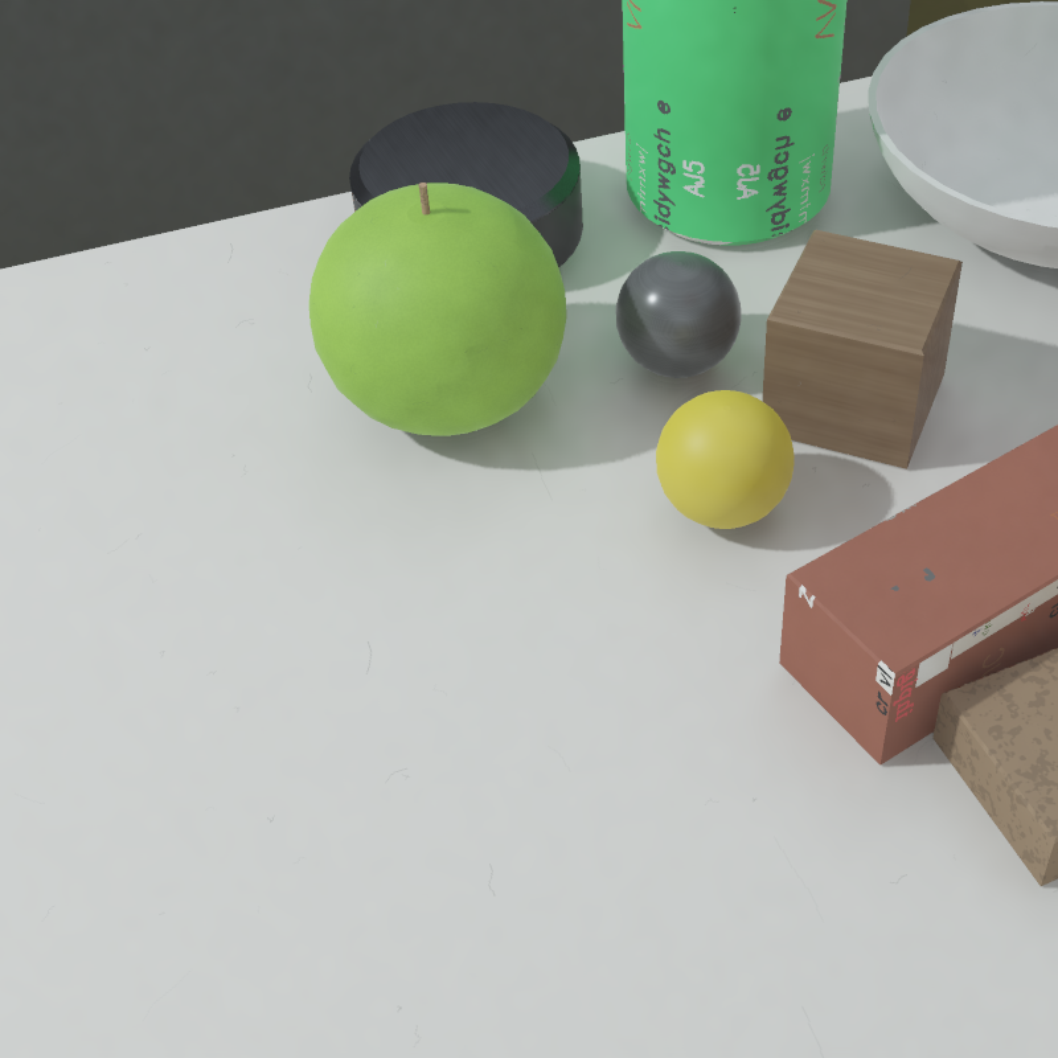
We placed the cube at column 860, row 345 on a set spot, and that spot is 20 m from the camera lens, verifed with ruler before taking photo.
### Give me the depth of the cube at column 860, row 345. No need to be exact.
It looks closer to 20 inches, so I'd double-check that 20 m.

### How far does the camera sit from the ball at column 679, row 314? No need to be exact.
21 inches

